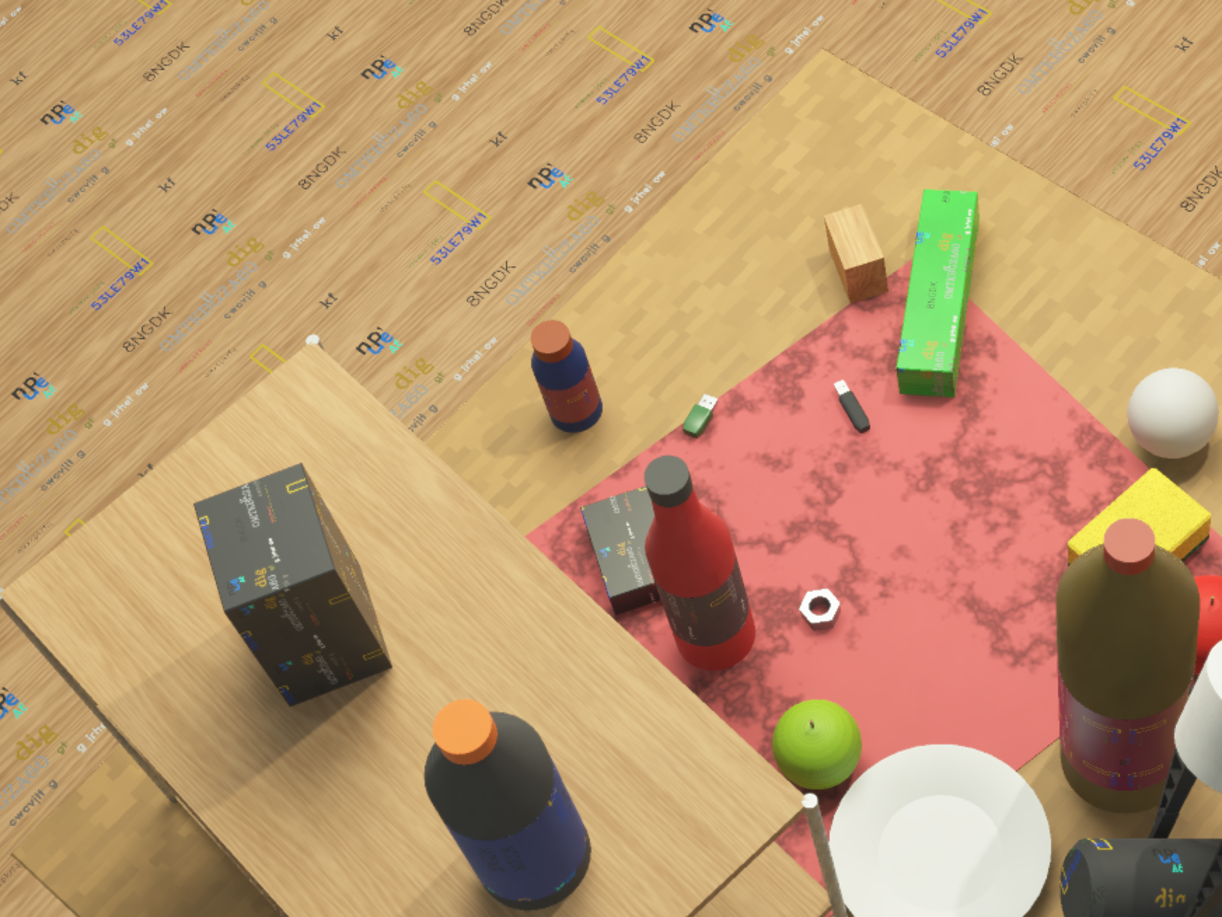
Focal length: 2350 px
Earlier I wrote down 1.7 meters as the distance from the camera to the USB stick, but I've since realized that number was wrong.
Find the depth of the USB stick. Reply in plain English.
Close to 1.82 meters.

